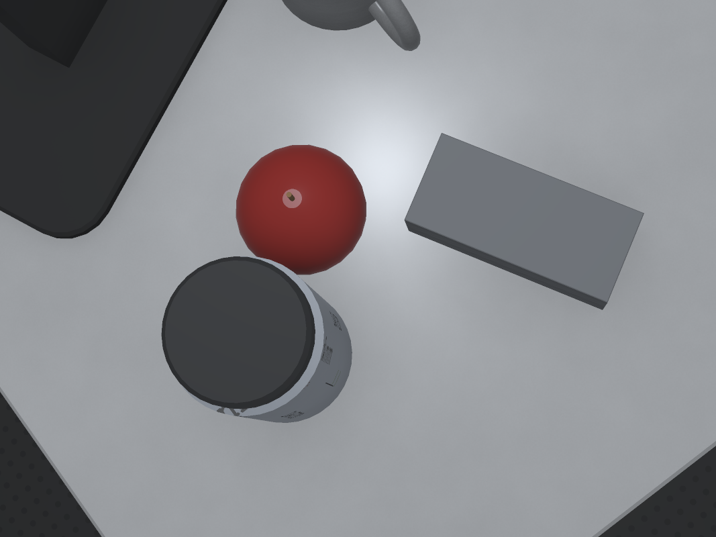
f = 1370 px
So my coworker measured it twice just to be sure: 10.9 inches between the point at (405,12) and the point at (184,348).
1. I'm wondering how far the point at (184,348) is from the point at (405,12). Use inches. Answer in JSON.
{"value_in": 10.9}
